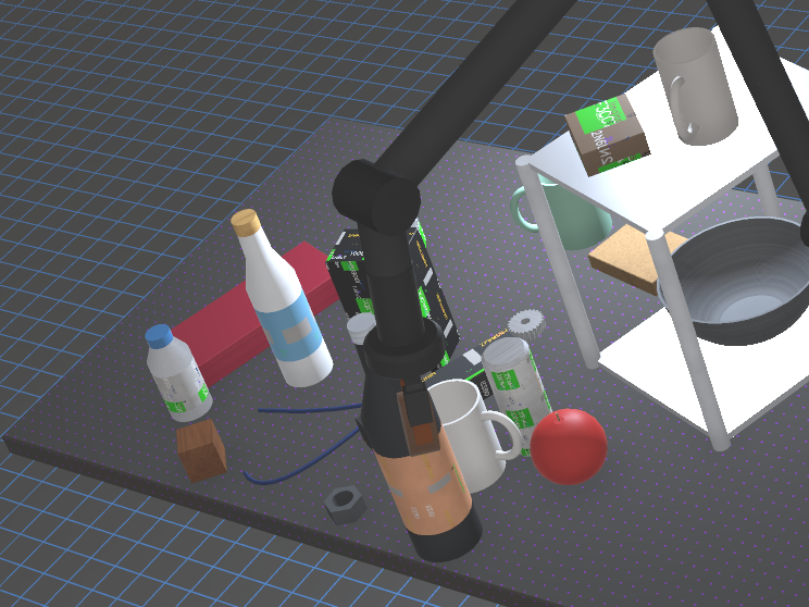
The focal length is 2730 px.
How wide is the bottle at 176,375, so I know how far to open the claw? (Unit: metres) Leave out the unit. 0.05
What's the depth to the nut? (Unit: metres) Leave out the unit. 2.97
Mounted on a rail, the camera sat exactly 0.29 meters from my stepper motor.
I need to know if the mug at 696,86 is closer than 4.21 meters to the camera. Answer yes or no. yes
